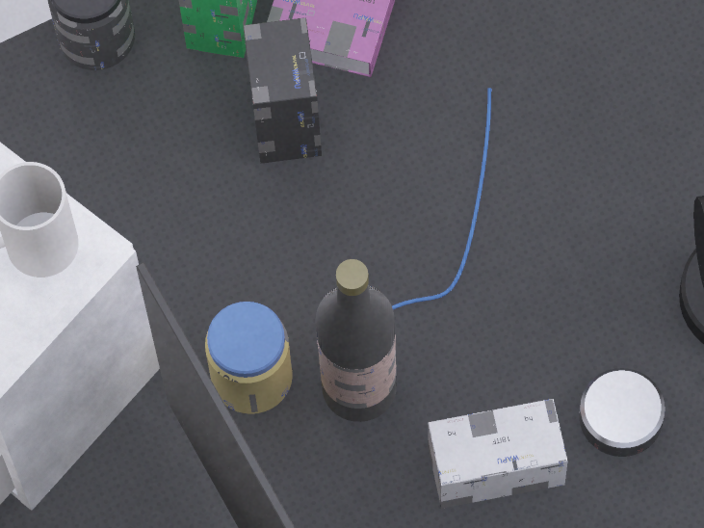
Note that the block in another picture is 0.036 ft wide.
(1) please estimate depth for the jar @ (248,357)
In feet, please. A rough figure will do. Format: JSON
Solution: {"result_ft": 10}
